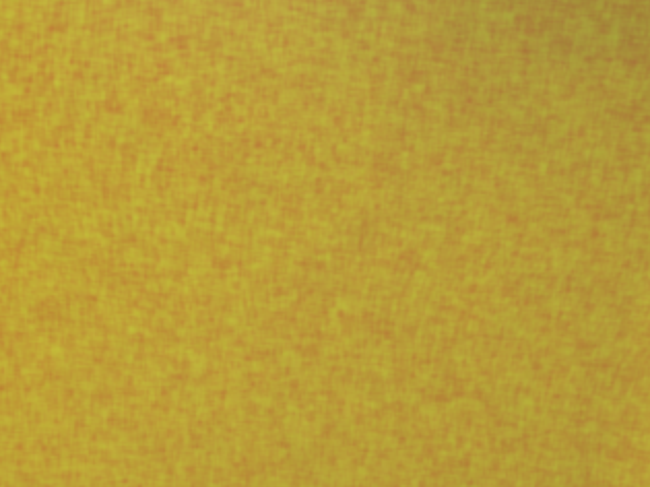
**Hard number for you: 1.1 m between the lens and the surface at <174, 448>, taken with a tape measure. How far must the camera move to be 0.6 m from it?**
0.5 m

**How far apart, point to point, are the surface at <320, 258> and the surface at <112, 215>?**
0.202 m

